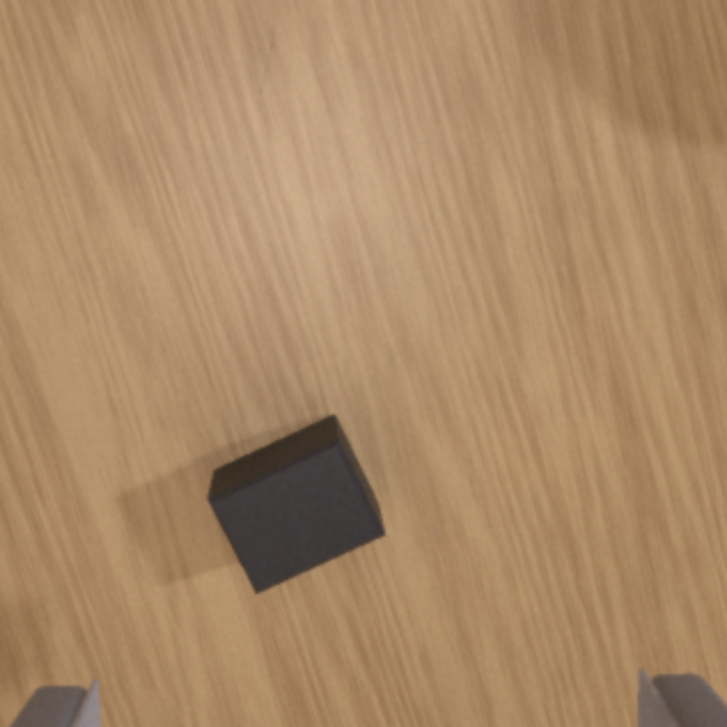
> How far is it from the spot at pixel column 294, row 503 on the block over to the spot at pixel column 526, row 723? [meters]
0.071 metres
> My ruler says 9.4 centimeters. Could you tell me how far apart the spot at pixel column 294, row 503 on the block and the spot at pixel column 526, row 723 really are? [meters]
0.094 metres
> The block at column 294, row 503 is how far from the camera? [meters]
0.236 metres
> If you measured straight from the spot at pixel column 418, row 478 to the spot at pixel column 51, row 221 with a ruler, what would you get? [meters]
0.109 metres
